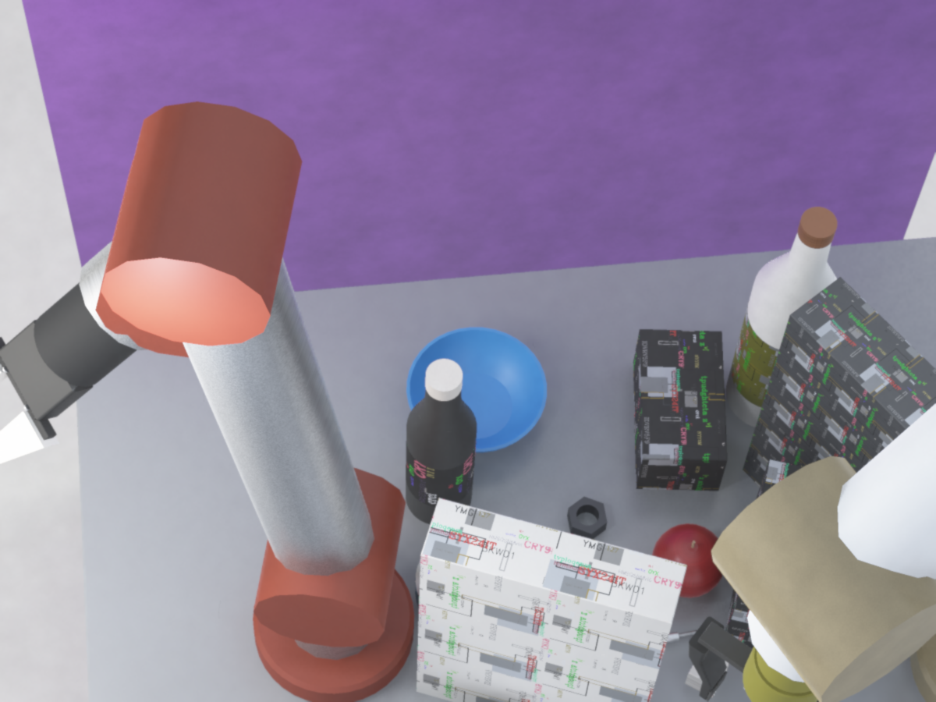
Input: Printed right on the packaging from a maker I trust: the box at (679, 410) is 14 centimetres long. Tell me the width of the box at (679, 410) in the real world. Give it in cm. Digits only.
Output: 8
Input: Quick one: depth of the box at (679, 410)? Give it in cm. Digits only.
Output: 204
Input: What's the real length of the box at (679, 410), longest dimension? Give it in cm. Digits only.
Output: 14
